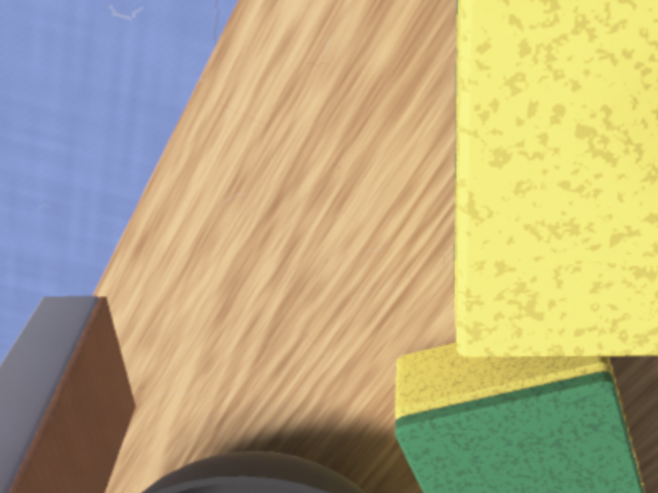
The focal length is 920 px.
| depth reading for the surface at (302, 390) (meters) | 0.29 |
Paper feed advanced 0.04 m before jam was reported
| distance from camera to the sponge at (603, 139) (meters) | 0.2 |
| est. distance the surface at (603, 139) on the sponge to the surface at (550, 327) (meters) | 0.05 |
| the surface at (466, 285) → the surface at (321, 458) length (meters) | 0.11 |
